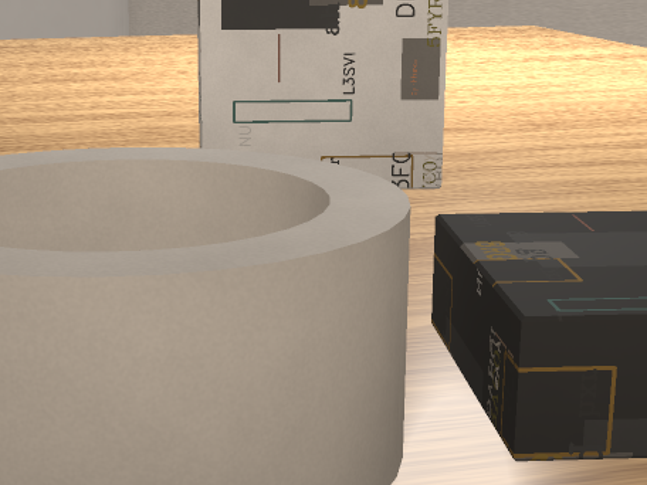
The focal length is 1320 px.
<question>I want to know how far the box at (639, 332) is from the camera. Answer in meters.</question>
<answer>0.24</answer>
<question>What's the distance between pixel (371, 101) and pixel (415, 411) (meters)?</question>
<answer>0.217</answer>
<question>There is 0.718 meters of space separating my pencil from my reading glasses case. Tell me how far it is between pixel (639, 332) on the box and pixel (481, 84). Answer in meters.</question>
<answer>0.53</answer>
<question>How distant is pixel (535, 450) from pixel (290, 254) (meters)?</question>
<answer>0.071</answer>
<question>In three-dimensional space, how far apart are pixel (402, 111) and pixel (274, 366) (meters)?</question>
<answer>0.28</answer>
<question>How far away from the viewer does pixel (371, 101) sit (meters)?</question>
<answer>0.468</answer>
